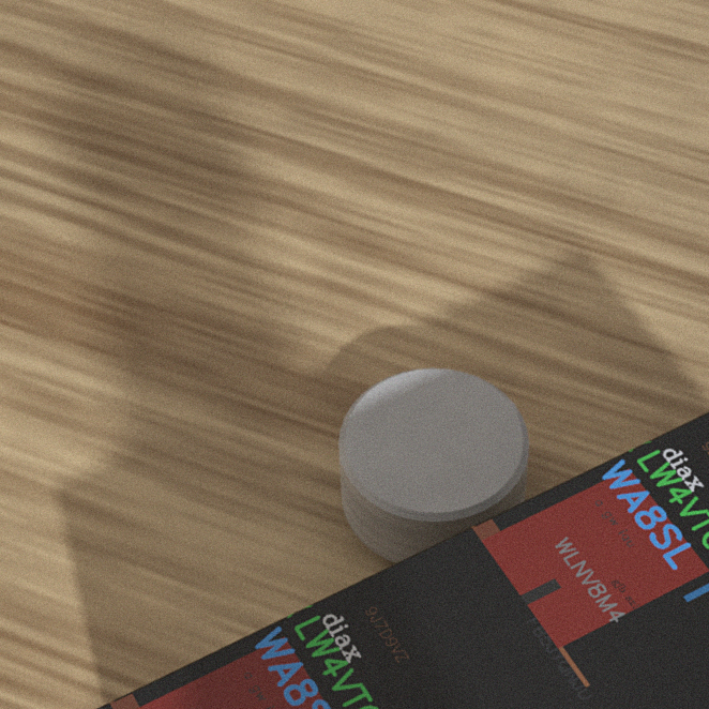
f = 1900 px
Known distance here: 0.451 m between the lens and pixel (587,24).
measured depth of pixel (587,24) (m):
0.451
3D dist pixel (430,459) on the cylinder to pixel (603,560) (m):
0.069
